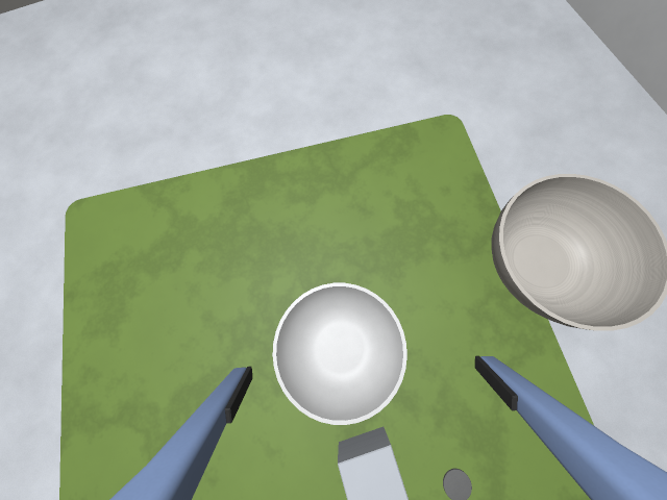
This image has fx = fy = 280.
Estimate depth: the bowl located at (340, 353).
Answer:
25.5 cm, roughly.
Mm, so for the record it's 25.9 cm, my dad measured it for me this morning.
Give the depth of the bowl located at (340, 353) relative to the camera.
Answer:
Depth: 25.9 cm.
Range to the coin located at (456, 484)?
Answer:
It's 23.1 cm away.
